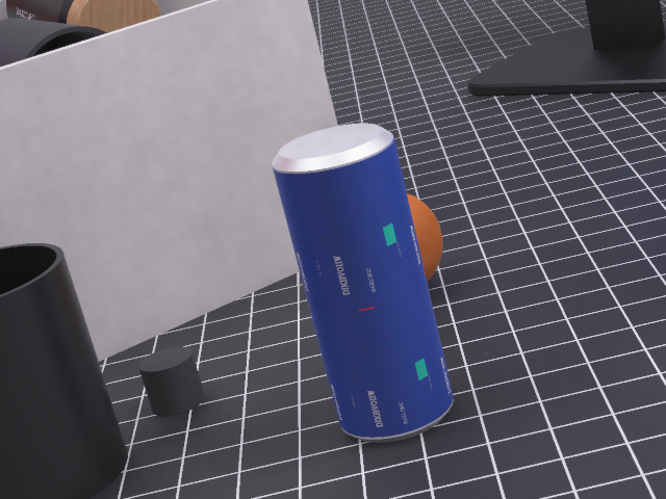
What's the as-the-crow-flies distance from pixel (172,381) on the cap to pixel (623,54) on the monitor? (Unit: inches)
about 23 inches
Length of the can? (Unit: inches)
about 5.5 inches
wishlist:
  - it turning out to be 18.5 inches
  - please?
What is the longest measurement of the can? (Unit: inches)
about 5.5 inches
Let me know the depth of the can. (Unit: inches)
about 23.5 inches
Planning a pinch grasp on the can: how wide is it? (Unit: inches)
about 2 inches
